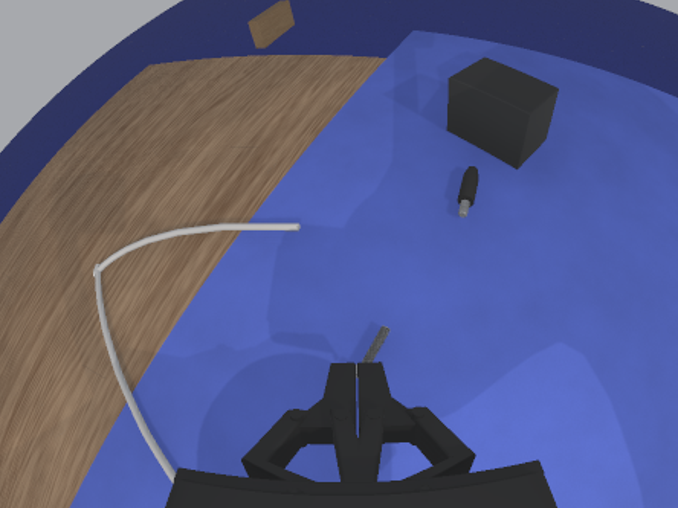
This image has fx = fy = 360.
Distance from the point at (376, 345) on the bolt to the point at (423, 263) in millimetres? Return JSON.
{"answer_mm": 55}

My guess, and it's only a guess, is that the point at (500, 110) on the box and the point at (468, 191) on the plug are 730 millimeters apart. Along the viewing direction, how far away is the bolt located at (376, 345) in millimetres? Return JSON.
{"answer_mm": 168}

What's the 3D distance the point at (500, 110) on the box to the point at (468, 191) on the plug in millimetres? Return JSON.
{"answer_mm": 57}

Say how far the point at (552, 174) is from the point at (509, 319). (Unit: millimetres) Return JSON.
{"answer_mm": 114}

